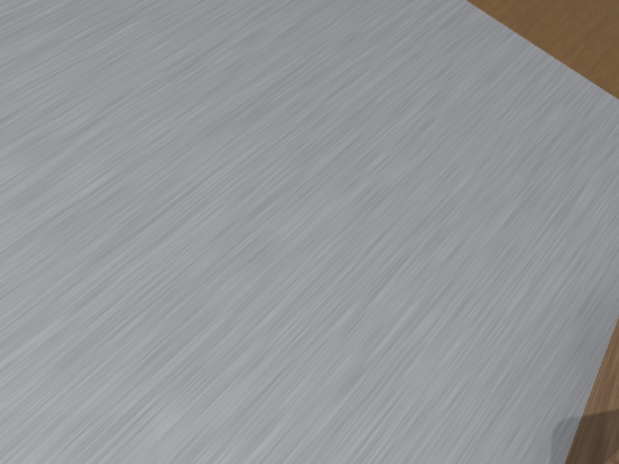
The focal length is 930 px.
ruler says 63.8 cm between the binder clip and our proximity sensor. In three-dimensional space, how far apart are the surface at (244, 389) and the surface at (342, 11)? roughly 18.7 cm
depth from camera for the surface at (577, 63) roughly 210.7 cm
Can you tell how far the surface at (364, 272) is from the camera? roughly 30 cm
